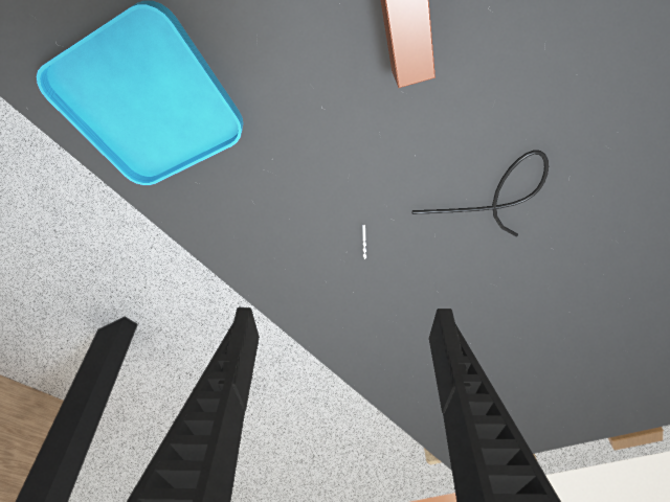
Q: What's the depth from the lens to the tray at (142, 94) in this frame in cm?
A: Maybe 40.9 cm.
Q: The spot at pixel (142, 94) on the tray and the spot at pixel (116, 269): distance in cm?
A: roughly 137.1 cm
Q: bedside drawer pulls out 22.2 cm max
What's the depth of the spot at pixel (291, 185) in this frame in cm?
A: Around 49.9 cm.
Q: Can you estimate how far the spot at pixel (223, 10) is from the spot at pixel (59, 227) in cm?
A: Around 139.1 cm, point to point.
